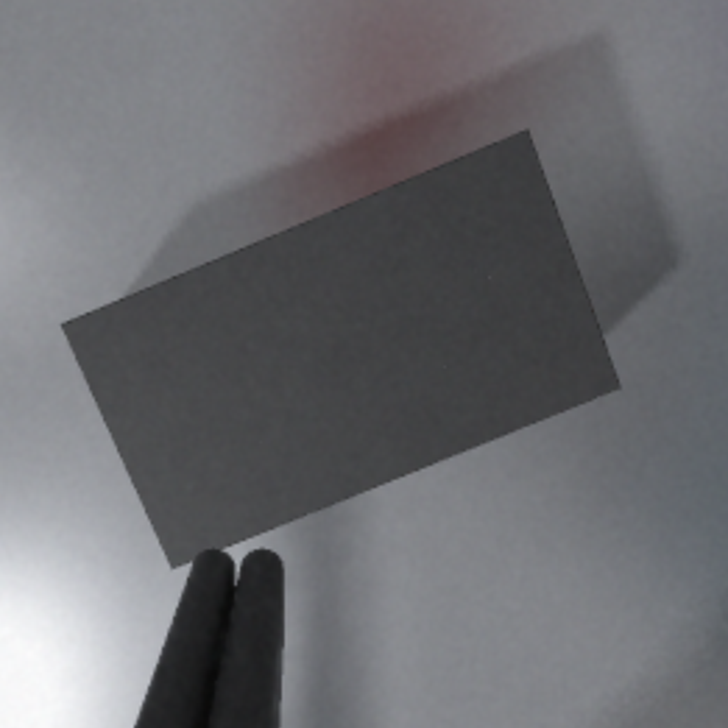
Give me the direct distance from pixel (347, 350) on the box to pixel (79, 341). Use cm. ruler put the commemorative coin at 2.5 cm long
10
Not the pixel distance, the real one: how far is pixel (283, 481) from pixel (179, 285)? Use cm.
8
